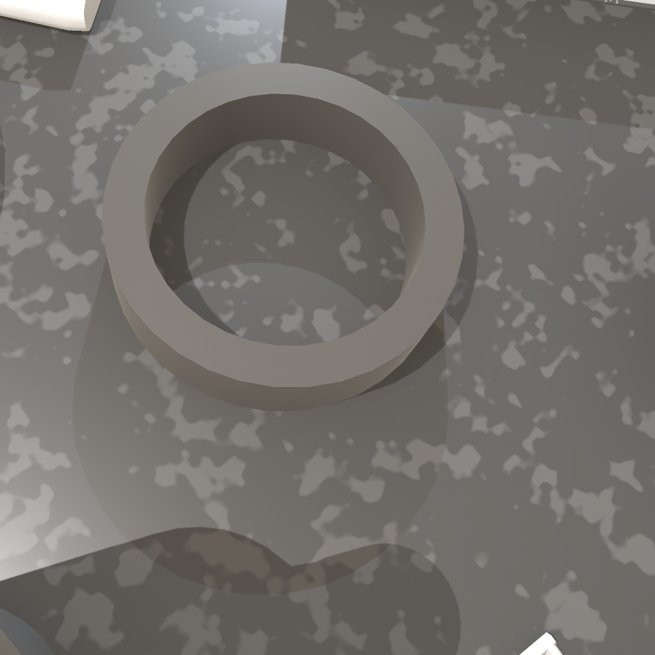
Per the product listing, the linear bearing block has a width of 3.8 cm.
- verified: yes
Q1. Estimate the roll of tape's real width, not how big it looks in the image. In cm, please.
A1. I'd say 9.7 cm.

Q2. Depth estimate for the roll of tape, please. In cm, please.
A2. Around 25.3 cm.

